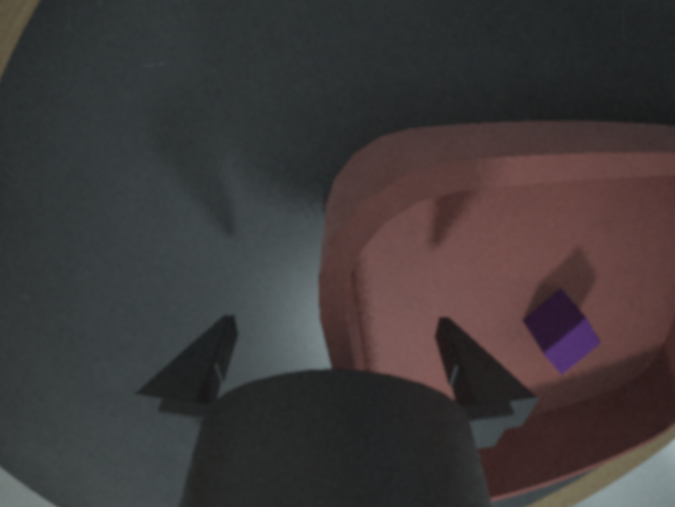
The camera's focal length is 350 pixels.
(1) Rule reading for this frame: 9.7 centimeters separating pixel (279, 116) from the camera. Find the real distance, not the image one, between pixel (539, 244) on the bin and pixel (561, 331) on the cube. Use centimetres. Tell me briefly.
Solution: Straight line: 3.3 centimeters.
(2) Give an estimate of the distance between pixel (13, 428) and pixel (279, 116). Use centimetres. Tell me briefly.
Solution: 37.7 centimeters
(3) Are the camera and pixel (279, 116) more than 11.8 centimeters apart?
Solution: no
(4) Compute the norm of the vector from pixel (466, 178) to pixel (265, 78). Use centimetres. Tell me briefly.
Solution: 6.6 centimeters
